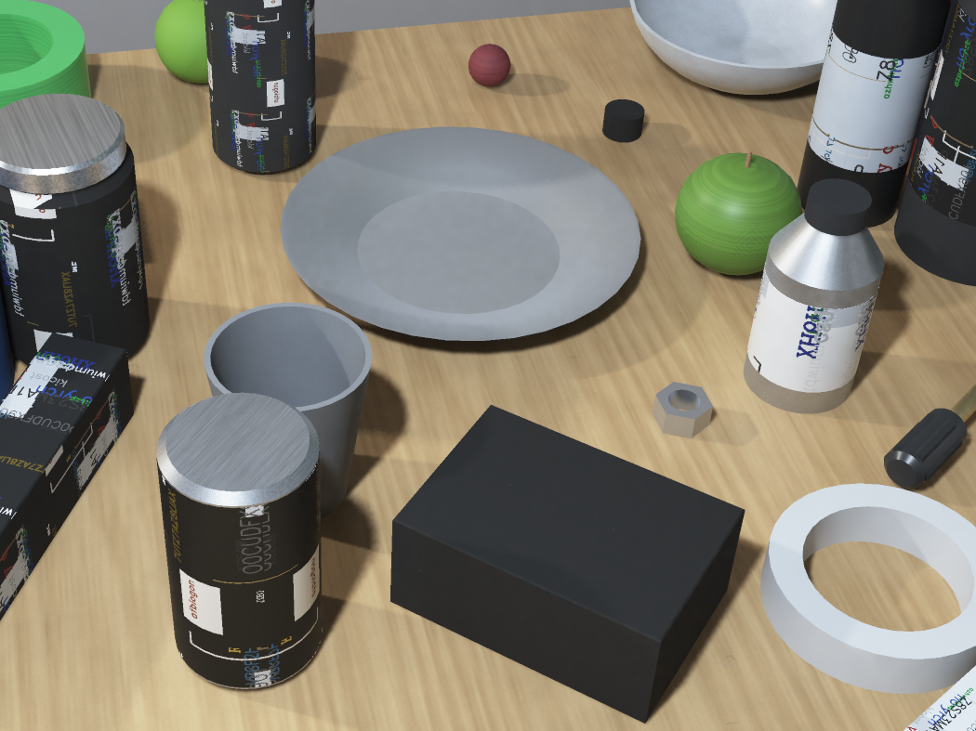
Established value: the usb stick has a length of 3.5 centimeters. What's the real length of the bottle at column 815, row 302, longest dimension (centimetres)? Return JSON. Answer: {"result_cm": 12.5}
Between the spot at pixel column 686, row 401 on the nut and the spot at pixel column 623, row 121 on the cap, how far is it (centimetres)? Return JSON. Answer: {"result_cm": 25.1}
